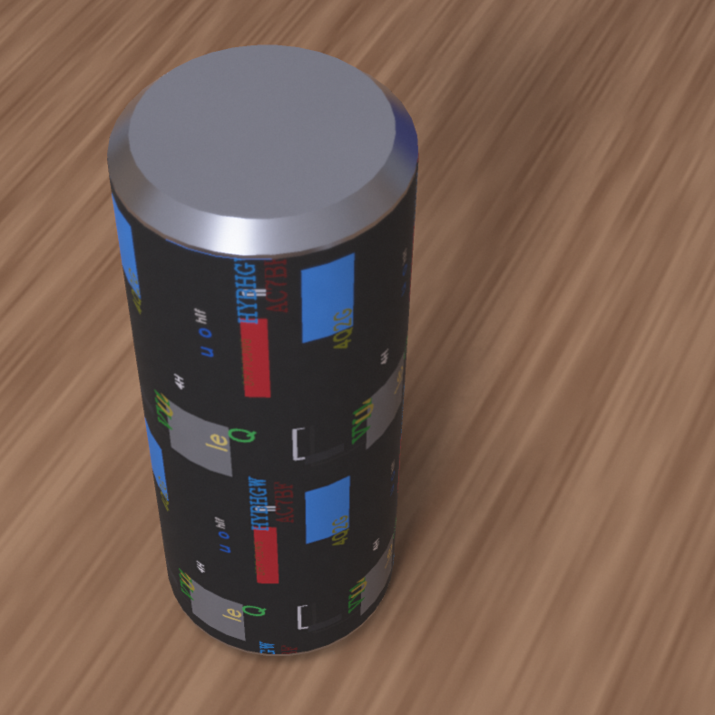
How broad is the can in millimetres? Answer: 50 millimeters
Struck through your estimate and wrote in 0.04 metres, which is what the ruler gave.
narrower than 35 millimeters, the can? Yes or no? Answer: no
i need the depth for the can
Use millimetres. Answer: 197 millimeters
